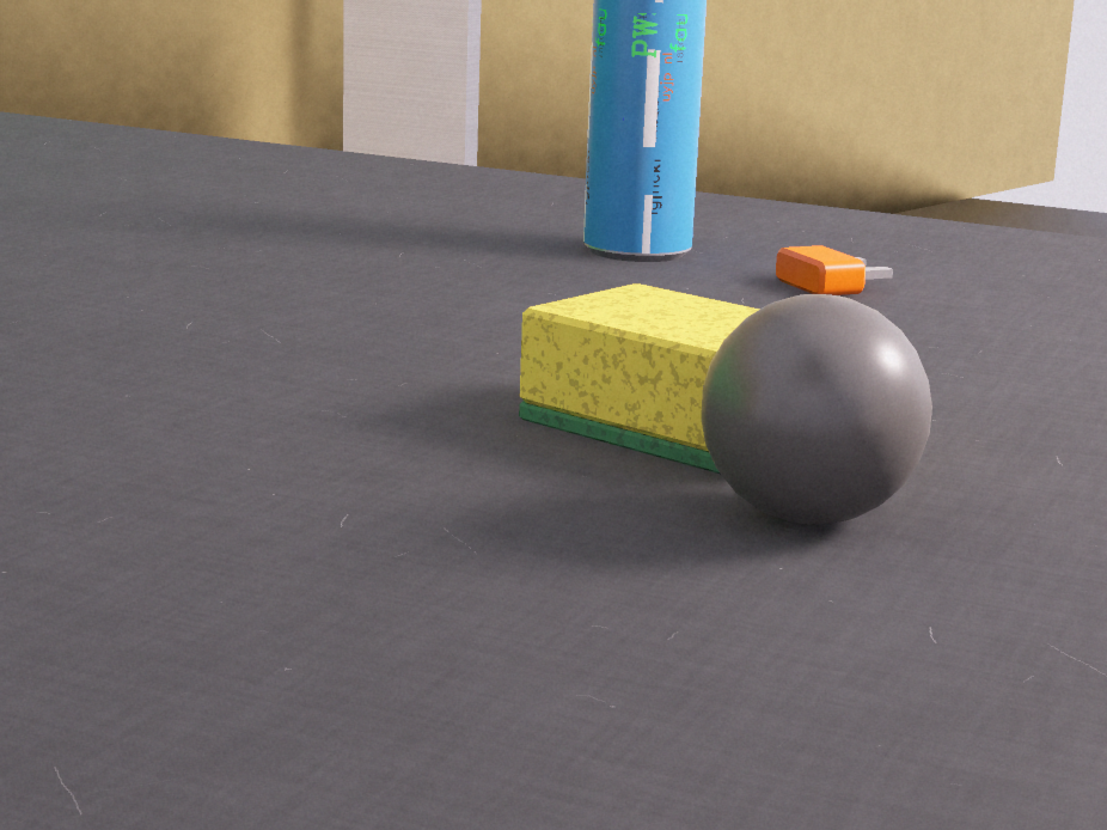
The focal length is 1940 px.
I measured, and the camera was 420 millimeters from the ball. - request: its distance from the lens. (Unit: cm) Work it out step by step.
Distance from the camera ~ 42.0 cm (given)
Answer: 42.0 cm
